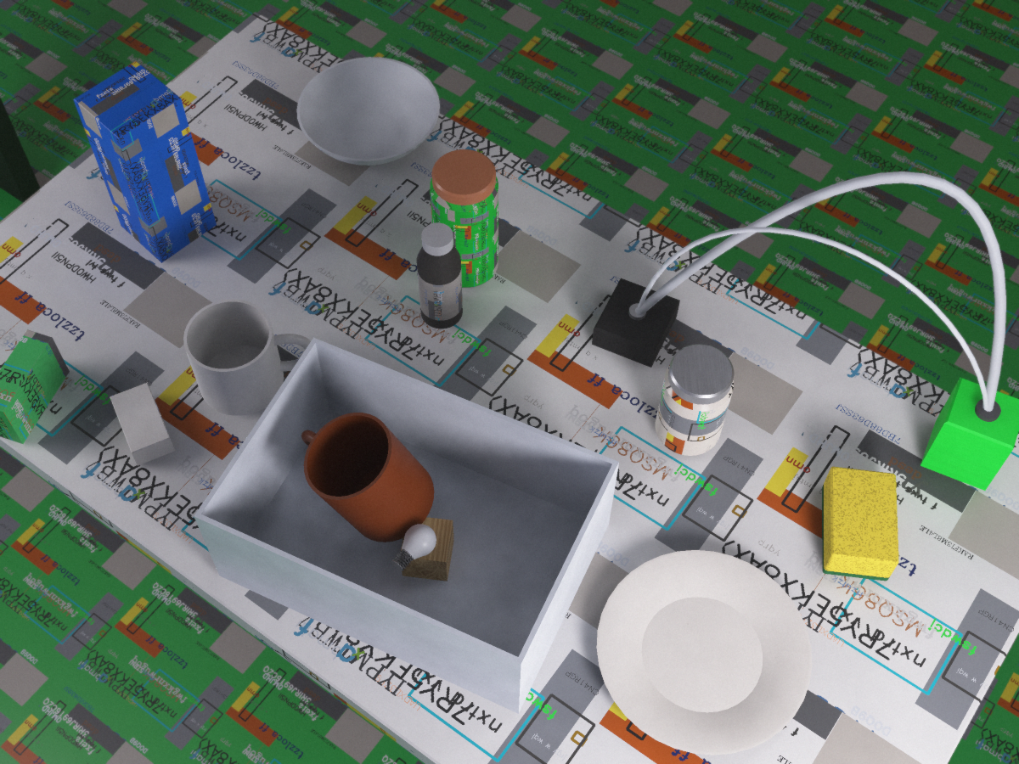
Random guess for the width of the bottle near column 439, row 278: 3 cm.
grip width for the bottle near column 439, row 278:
4 cm
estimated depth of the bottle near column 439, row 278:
127 cm
